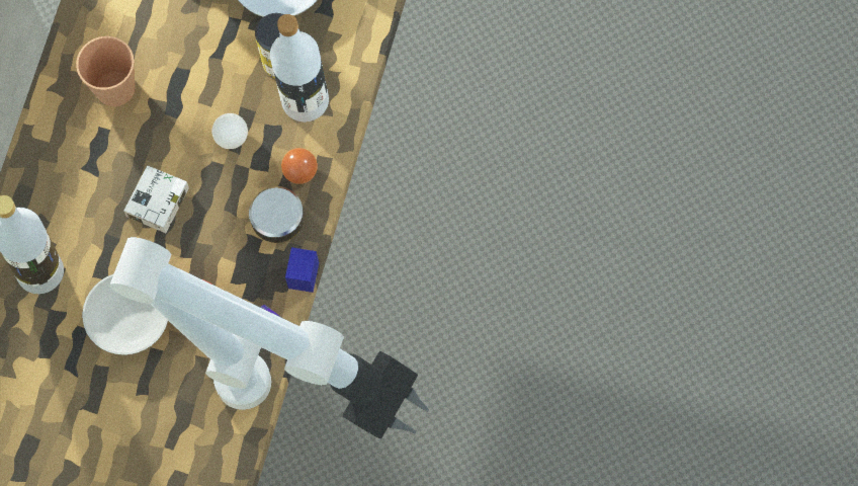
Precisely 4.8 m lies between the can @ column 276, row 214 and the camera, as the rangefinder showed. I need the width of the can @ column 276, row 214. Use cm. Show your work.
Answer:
Depth ≈ 480.0 cm (your figure)
Endpoints: (250, 221), (302, 208)
Apparent size = √((302 − 250)² + (221 − 208)²) = 54 px
Focal length ≈ 2750 px
Physical size = depth × apparent size / focal length = 480.0 × 54 / 2750 = 9.4 cm
